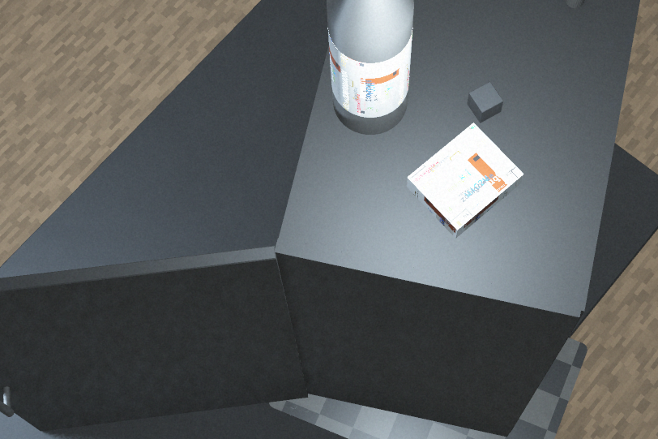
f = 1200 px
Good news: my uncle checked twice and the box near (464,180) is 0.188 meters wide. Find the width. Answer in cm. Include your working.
True size ≈ 18.8 cm, as given
No estimate is needed, so the answer is 18.8 cm.
